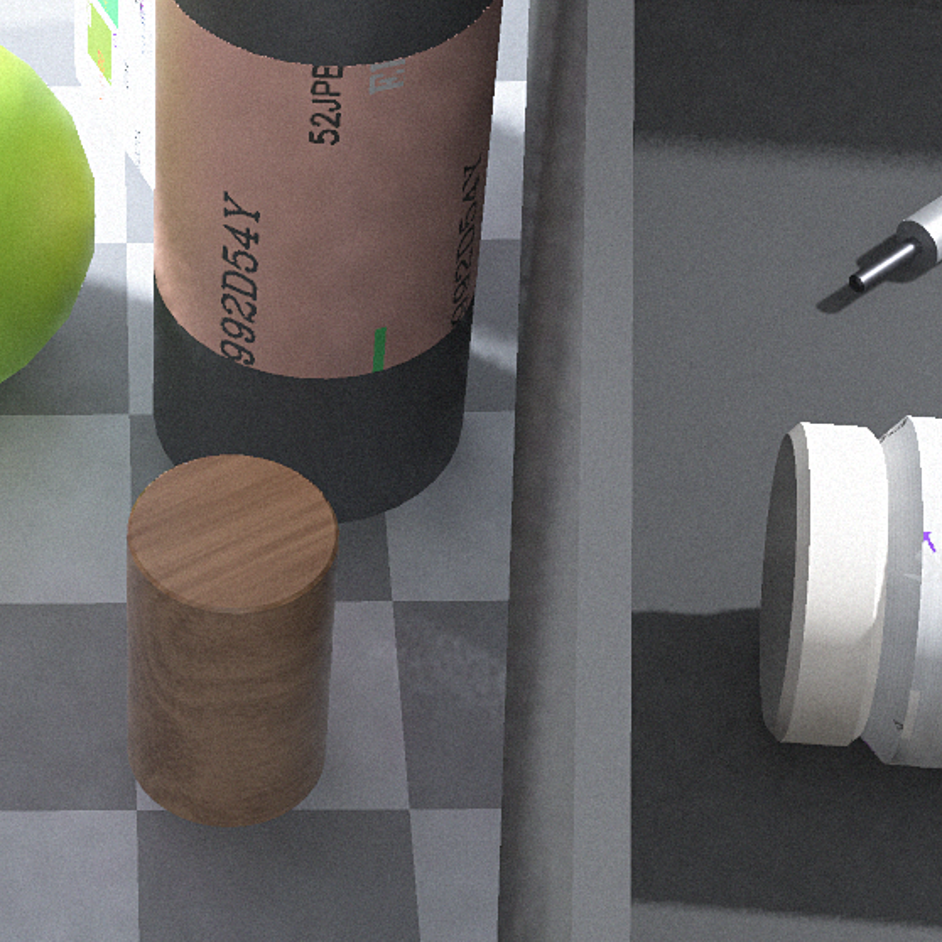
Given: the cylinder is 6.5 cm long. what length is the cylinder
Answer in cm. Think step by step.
Real size ≈ 6.5 cm (from the question)
No estimate is needed, so the answer is 6.5 cm.
